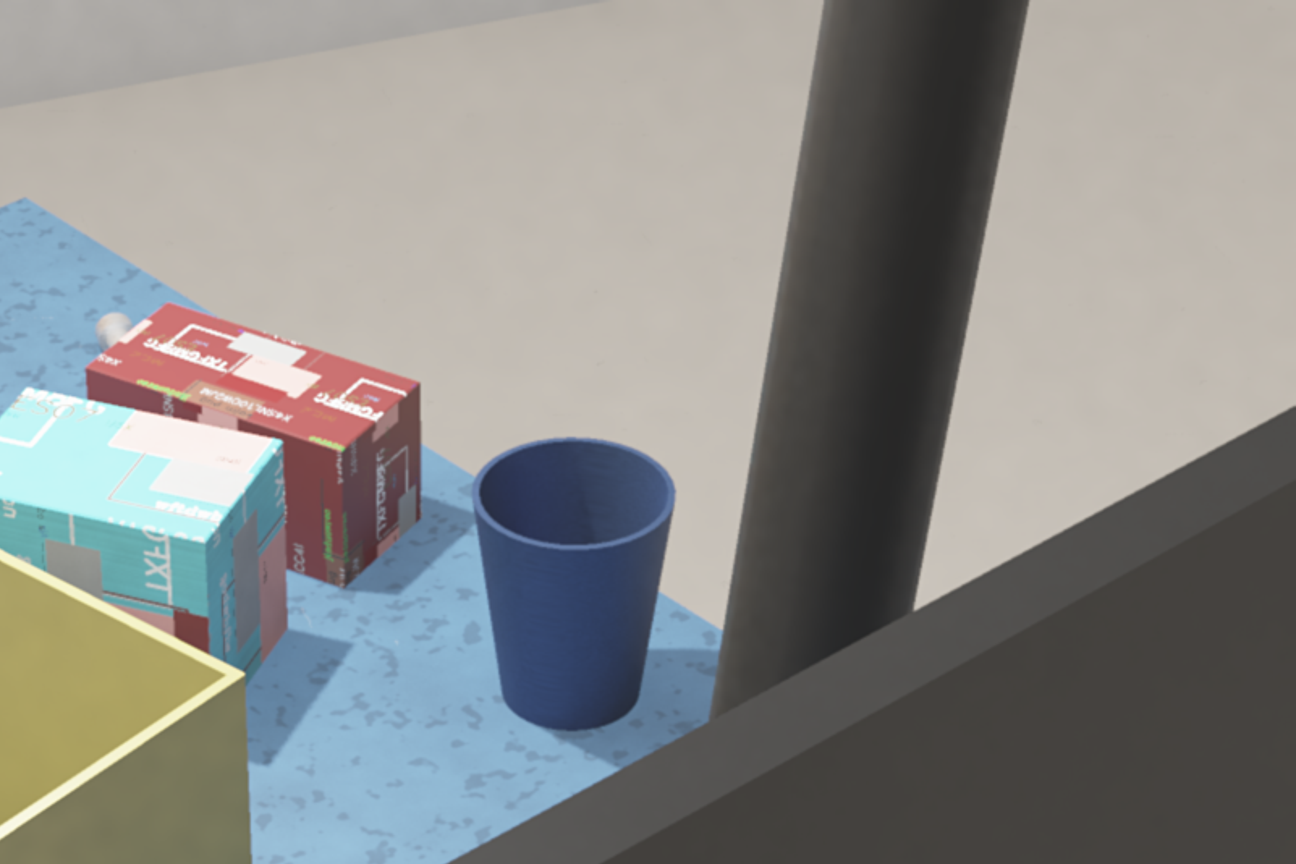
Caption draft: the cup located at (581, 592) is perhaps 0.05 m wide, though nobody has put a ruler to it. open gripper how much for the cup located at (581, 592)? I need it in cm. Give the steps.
Distance from the camera ~ 179.9 cm
Endpoints: (482, 567), (656, 598)
Apparent size = sqrt((656 - 482)**2 + (598 - 567)**2) = 177 px
Focal length ~ 4320 px
Physical size = distance from the camera * apparent size / focal length = 179.9 * 177 / 4320 = 7.4 cm
